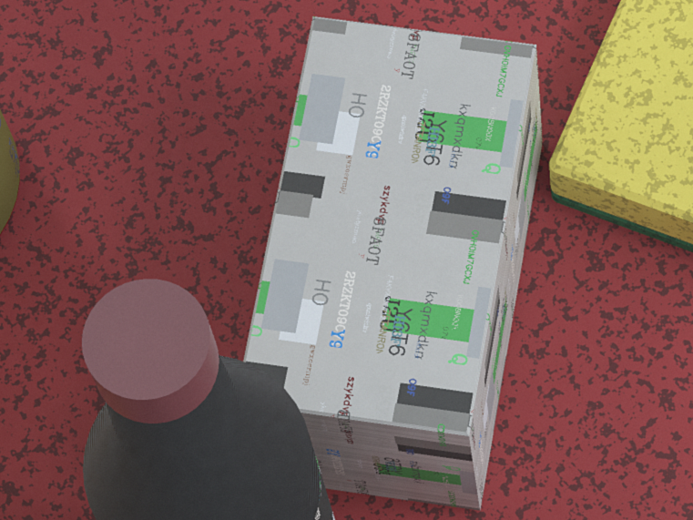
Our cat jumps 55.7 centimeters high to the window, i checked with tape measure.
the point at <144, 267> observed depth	98 centimeters.
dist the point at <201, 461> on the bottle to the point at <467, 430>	13.2 centimeters.
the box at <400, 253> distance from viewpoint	89.6 centimeters.
